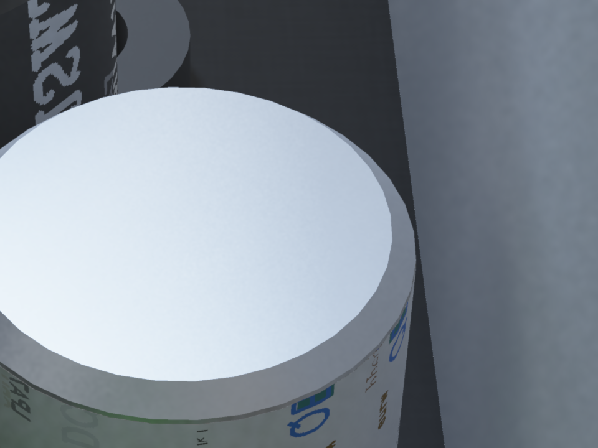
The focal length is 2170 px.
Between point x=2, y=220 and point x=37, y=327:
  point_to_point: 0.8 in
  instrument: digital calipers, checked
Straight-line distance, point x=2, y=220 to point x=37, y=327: 0.8 in.
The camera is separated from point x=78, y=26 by 12.9 in.
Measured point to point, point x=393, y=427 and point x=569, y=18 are 2.7 in apart.
